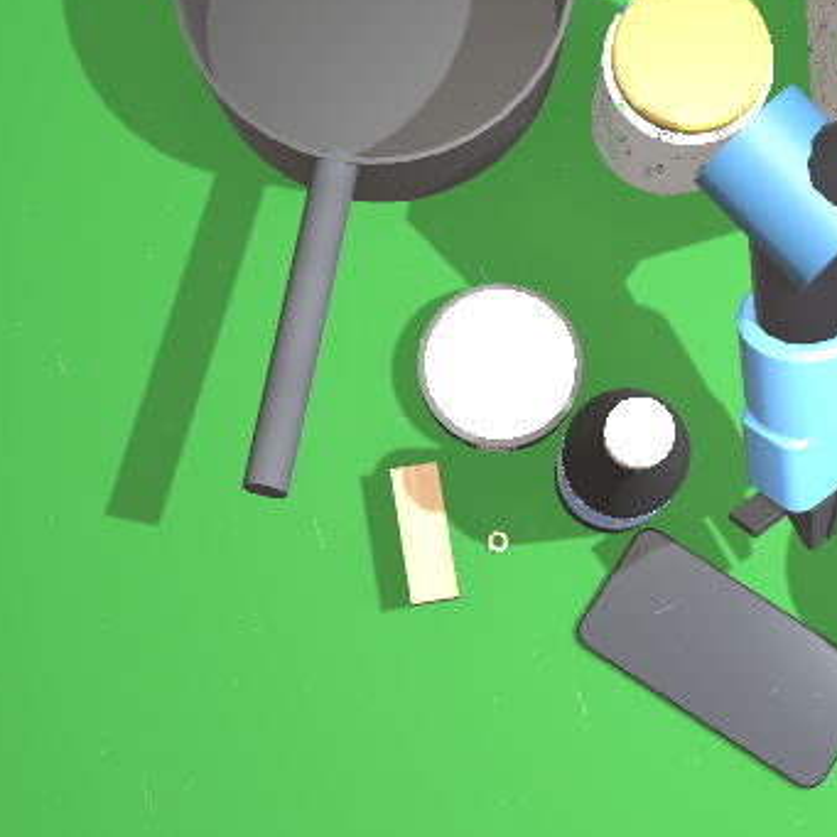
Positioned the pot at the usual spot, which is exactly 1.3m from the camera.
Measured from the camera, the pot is 1.3m away.
